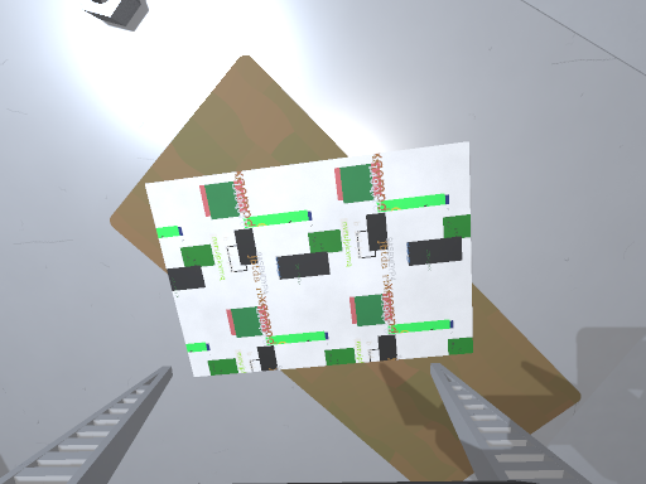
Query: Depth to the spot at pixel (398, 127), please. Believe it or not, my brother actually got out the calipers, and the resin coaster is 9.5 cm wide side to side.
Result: Depth: 29.2 cm.
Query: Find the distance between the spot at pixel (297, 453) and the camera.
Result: The spot at pixel (297, 453) sits about 38.5 cm away.
